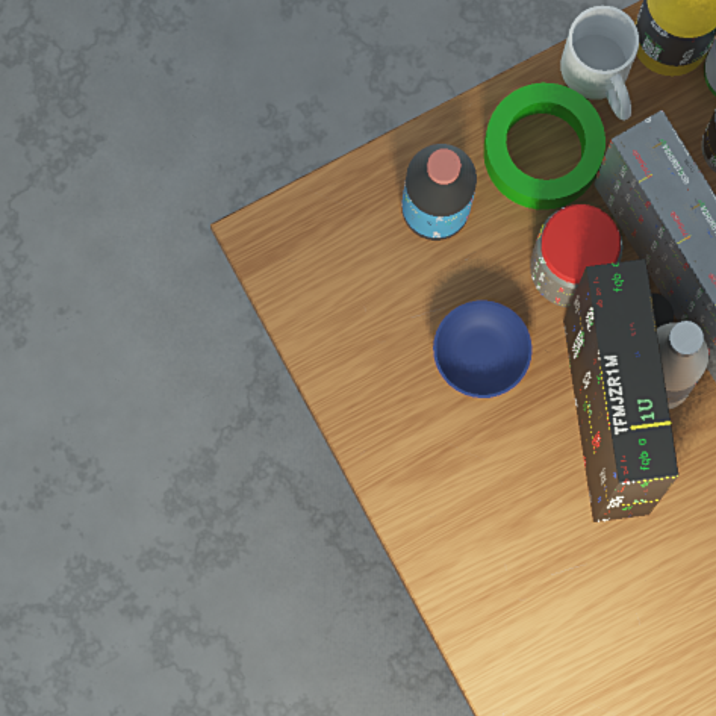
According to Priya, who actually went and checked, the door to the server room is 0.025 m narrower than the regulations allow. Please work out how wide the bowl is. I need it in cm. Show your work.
Distance from the camera ≈ 366.0 cm
Endpoints: (448, 314), (517, 384)
Apparent span = √((517 - 448)² + (384 - 314)²) = 98 px
Focal length ≈ 3860 px
True span = distance from the camera × apparent span / focal length = 366.0 × 98 / 3860 = 9.3 cm
